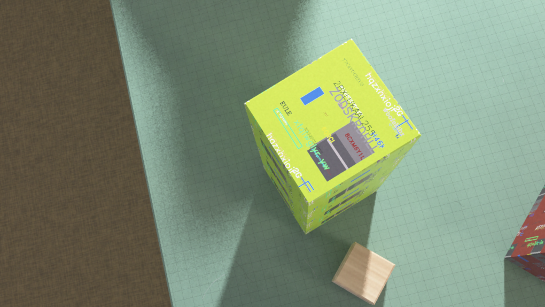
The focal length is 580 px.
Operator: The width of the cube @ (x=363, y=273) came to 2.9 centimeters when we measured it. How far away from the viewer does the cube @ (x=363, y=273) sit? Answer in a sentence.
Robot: The cube @ (x=363, y=273) has a depth from the camera of 36.6 centimeters.
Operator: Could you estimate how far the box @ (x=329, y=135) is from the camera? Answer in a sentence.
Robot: Seen from the camera, the box @ (x=329, y=135) lies at a depth of 26 centimeters.
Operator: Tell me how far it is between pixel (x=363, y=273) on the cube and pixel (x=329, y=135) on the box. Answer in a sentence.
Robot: The direct distance between pixel (x=363, y=273) on the cube and pixel (x=329, y=135) on the box works out to 14.2 centimeters.
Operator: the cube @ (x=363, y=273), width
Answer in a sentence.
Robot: The physical width of the cube @ (x=363, y=273) comes out to 2.9 centimeters.
